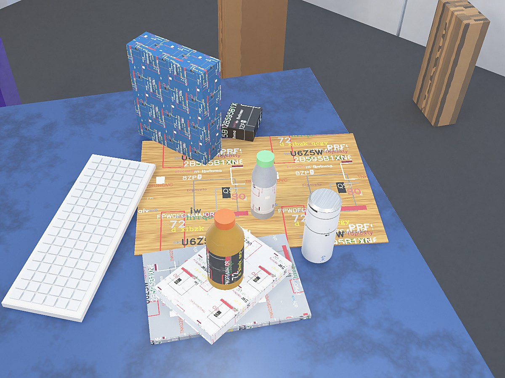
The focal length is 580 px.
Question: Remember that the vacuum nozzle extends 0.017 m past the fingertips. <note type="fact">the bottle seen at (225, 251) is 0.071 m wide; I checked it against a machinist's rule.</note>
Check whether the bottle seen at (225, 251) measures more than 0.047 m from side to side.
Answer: yes

